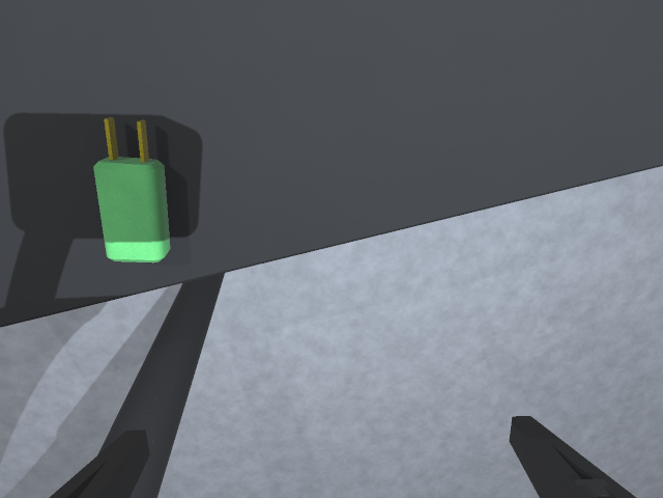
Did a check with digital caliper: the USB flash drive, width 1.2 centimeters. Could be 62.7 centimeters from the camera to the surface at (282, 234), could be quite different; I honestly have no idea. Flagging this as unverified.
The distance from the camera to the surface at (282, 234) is 20 centimeters.
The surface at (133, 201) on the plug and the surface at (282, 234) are 7 centimeters apart.
